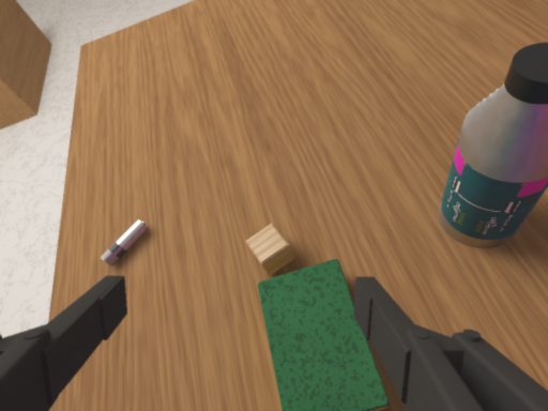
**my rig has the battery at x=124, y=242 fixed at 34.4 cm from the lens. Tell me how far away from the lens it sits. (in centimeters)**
34.4

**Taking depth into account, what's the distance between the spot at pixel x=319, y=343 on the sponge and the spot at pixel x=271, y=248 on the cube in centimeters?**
8.2

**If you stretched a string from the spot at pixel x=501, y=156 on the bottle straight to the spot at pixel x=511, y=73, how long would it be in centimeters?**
4.4

